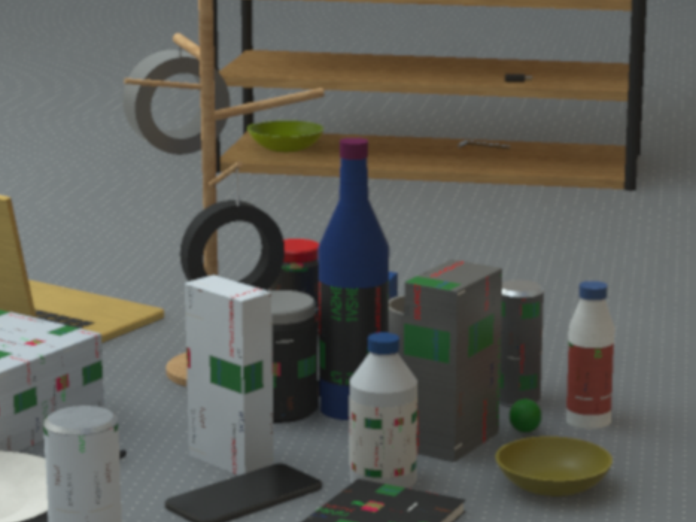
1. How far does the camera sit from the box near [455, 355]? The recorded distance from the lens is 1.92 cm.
That 1.92 cm doesn't fit this picture. I'd estimate 1.92m.
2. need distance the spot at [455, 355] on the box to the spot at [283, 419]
0.23m.
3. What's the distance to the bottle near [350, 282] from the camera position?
2.02m.
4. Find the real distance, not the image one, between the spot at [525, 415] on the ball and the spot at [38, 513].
0.53m.
